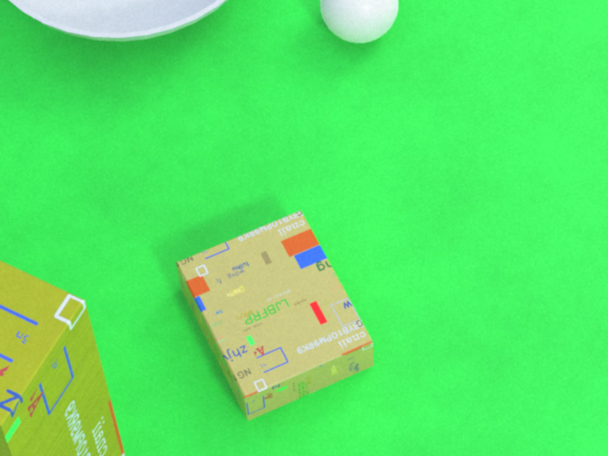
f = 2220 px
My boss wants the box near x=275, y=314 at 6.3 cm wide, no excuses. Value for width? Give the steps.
Distance from the camera ≈ 111.6 cm
Opposite edges: (210, 346), (339, 281)
Apparent size = √((339 - 210)² + (346 - 281)²) = 144 px
Physical size = distance from the camera · apparent size / focal length = 111.6 · 144 / 2220 = 7.2 cm
